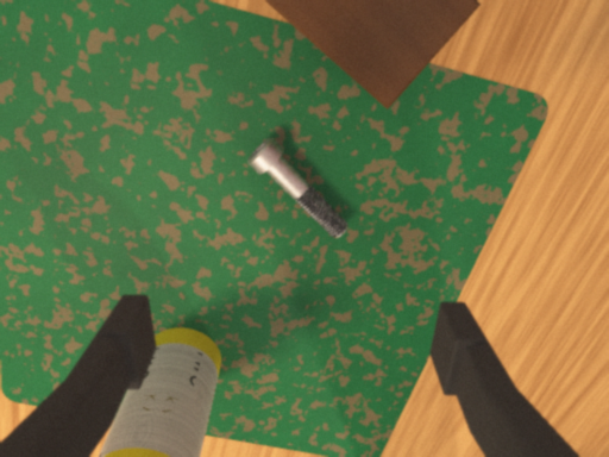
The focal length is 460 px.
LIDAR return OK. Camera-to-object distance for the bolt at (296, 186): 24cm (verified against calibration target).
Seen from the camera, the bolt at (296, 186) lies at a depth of 24cm.
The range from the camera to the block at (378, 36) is 16.9cm.
